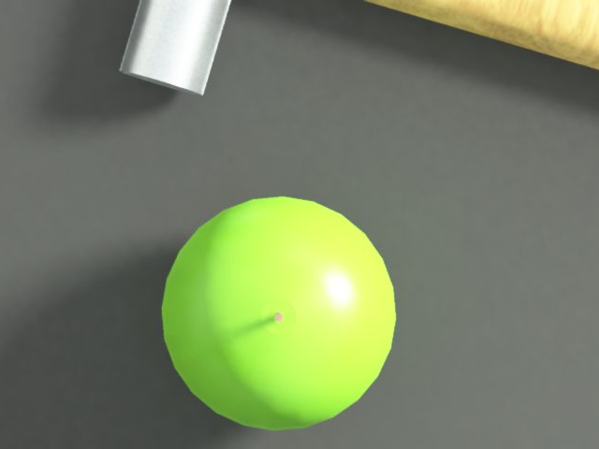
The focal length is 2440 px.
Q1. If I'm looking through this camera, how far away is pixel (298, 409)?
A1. Approx. 28.3 in.

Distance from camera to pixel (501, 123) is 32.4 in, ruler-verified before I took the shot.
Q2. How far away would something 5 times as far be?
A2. 162 in.

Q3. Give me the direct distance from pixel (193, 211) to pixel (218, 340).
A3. Approx. 3 in.

